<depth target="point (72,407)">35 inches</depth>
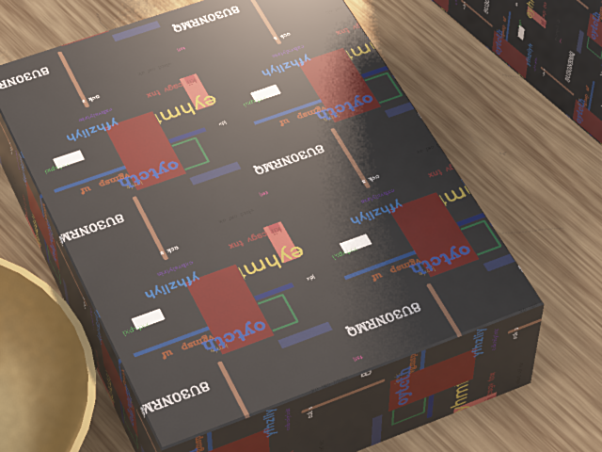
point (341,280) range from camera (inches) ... 35
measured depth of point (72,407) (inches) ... 35
